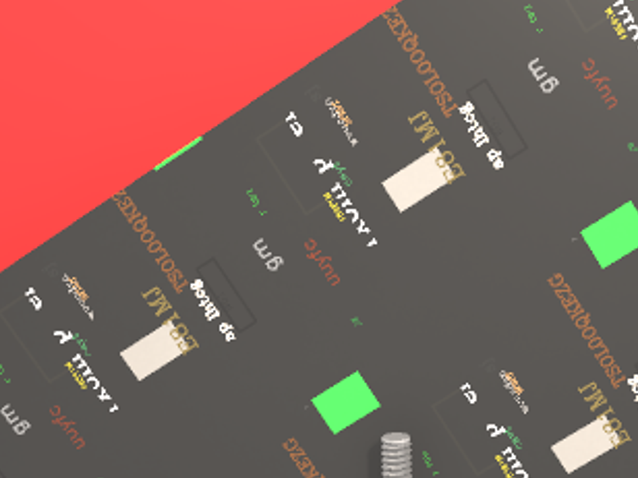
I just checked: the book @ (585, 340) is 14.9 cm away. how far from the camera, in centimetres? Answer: 14.9 cm
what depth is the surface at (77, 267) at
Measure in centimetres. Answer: 15.8 cm
